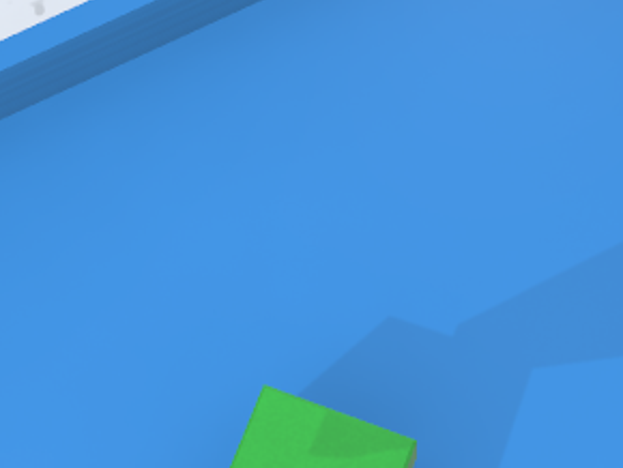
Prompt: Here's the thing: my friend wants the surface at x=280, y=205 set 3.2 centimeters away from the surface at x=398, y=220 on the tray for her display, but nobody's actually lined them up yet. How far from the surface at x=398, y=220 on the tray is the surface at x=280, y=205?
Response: about 2.3 centimeters

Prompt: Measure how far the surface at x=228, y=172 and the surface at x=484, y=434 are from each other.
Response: about 7 centimeters

